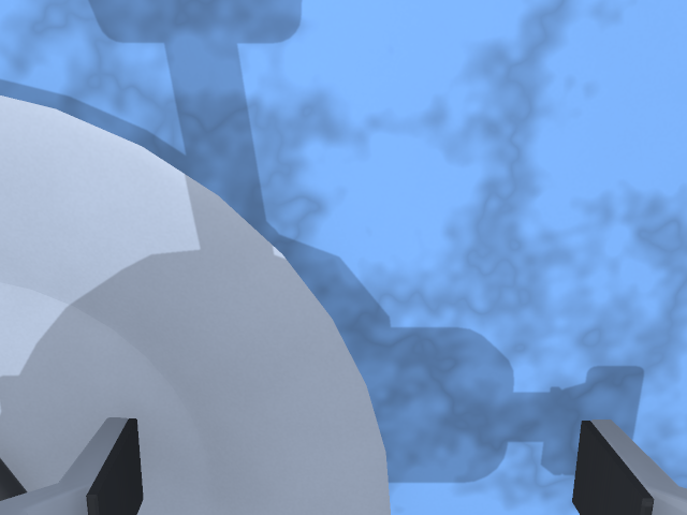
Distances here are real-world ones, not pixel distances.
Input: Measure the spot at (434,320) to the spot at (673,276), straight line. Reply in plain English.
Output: The Euclidean distance from the spot at (434,320) to the spot at (673,276) measures 0.055 metres.
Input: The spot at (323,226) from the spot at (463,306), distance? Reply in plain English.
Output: A string stretched from the spot at (323,226) to the spot at (463,306) would measure 0.038 metres.
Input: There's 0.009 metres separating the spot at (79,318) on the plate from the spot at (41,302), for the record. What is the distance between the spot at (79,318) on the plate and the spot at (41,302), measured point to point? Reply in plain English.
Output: Between the spot at (79,318) on the plate and the spot at (41,302), the distance is 0.009 metres.
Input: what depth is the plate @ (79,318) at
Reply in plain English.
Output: In camera coordinates, the plate @ (79,318) has a depth of 0.142 metres.
